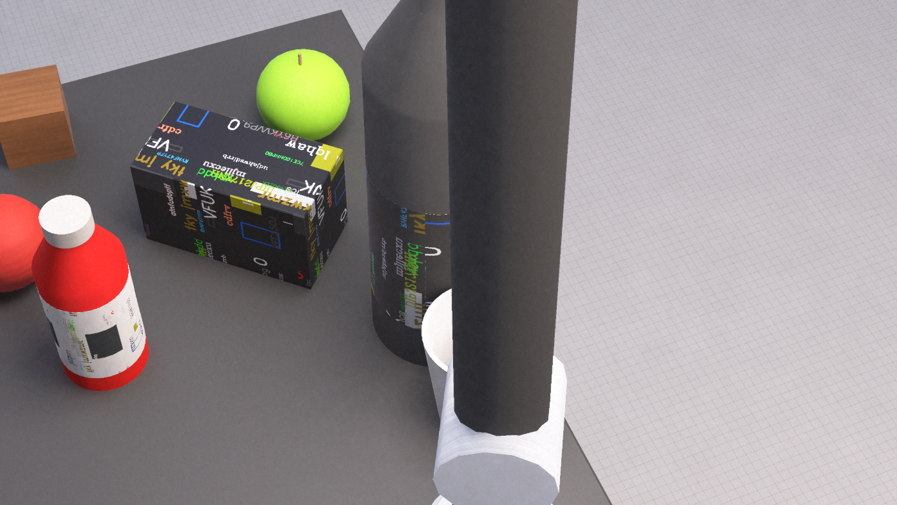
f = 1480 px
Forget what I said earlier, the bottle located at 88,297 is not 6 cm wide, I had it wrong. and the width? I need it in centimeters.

5.4

